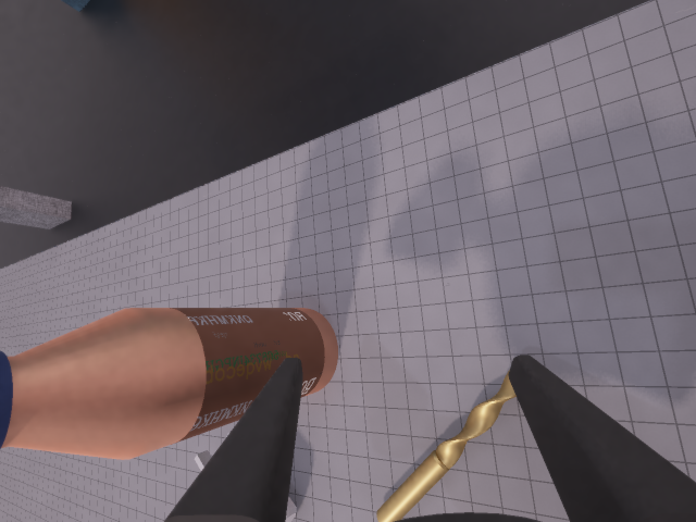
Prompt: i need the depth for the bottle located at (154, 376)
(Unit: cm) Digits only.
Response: 11.5

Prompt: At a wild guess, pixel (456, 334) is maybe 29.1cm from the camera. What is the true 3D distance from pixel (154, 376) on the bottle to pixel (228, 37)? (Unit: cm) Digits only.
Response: 165.1

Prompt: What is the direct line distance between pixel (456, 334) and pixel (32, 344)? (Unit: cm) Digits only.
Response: 54.9

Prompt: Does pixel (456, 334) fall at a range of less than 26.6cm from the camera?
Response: yep

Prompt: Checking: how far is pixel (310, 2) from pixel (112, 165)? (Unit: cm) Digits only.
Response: 131.5

